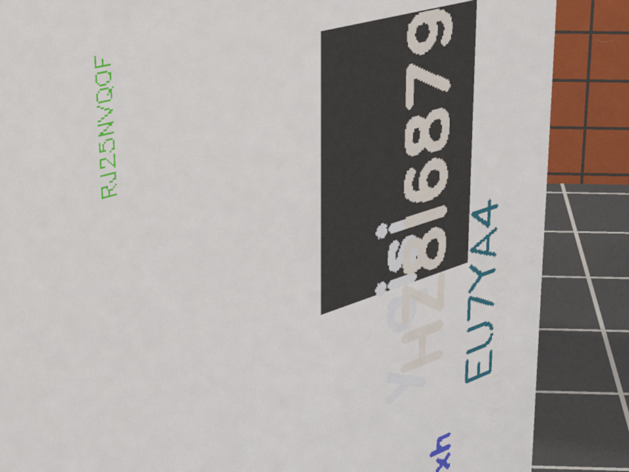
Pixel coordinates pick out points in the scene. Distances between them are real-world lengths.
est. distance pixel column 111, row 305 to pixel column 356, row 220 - 3.6 cm
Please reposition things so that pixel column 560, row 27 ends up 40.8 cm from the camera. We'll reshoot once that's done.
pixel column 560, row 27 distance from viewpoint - 79 cm
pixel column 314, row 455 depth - 19.5 cm
